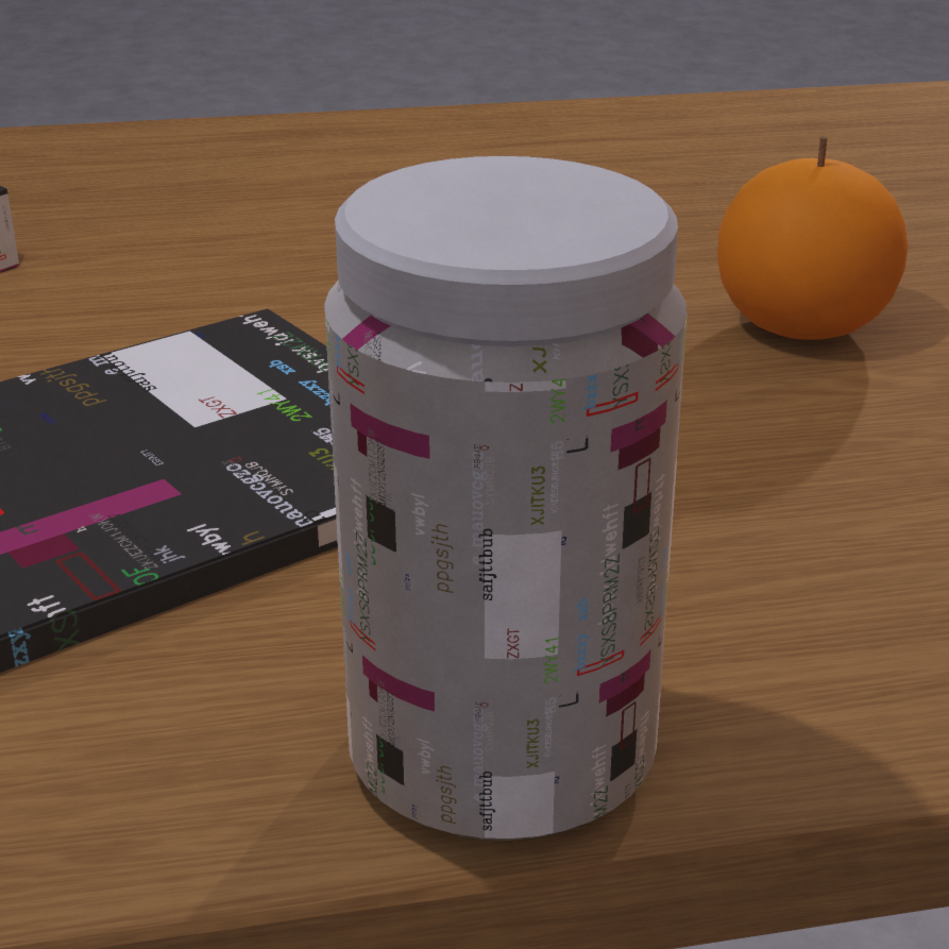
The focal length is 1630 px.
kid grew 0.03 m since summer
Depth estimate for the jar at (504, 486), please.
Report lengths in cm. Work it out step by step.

Real span: about 7.0 cm
Edge pixels: (336, 507), (674, 488)
Span in pixels = sqrt((674 - 336)^2 + (507 - 488)^2) = 339 px
Depth = focal length * real span / span in pixels = 1630 * 7.0 / 339 = 33.7 cm
